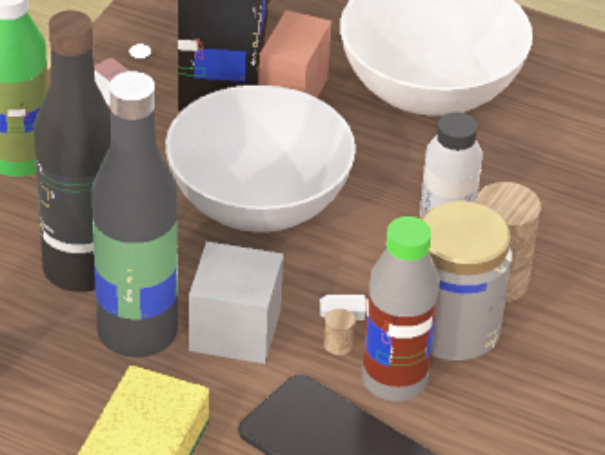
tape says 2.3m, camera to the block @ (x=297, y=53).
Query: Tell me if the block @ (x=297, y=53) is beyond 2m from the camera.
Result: yes
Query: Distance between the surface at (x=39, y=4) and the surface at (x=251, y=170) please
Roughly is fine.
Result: 2.2m
